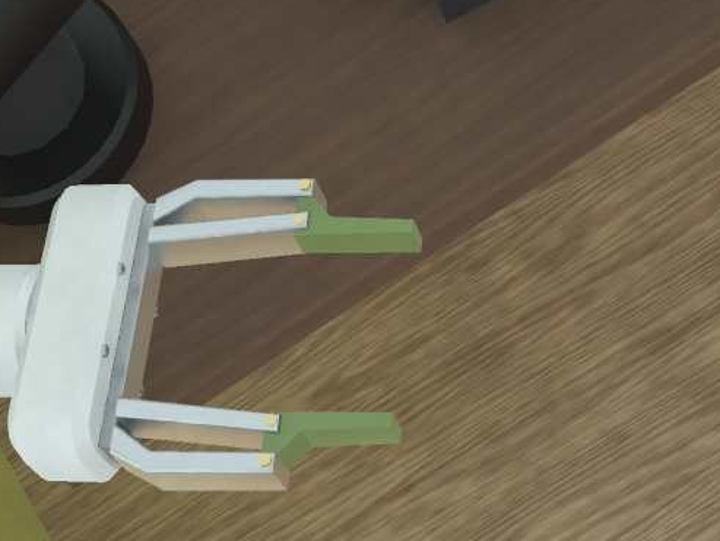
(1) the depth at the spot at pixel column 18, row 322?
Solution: 25.7 inches
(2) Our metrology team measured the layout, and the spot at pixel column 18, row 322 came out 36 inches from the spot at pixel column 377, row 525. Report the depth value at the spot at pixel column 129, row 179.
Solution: 35.4 inches
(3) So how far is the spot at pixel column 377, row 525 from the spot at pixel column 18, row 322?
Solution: 36 inches
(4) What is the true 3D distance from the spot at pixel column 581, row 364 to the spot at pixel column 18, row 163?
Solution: 30.7 inches
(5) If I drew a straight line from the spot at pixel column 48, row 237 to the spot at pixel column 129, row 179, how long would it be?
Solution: 9.1 inches
